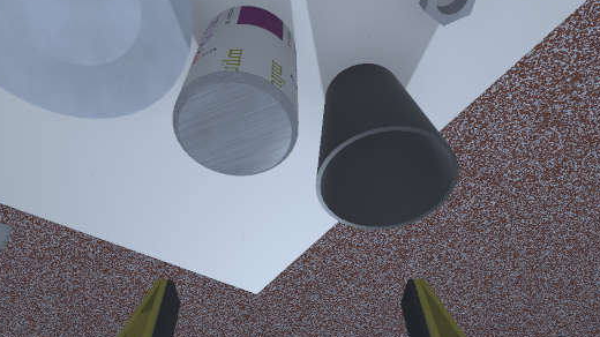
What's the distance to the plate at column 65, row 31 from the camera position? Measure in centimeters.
29

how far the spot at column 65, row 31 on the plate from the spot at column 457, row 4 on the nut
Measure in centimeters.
29

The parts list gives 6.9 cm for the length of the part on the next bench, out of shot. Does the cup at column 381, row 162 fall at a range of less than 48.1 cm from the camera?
yes

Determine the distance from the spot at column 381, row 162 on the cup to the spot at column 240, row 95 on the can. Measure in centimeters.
15.5

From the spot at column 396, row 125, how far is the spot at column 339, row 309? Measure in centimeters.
163.7

